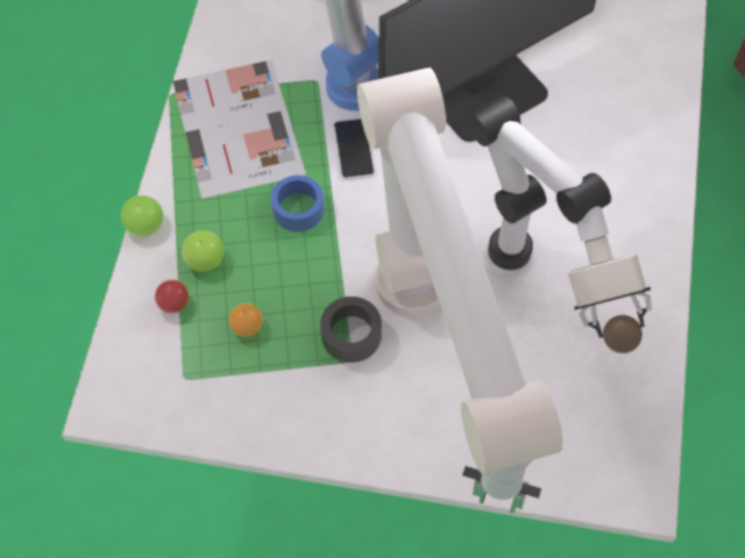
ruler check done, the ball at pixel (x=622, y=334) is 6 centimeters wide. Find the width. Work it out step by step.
Actual size ≈ 6.0 cm (from the question)
There's nothing to calculate: the width is 6.0 cm.
